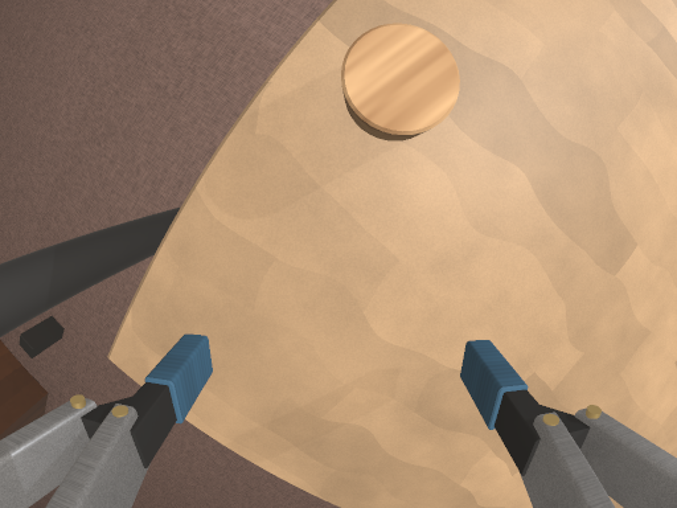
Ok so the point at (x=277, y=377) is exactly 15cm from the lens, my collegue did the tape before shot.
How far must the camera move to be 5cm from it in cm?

10cm

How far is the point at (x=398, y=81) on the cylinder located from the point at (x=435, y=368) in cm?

11.6cm

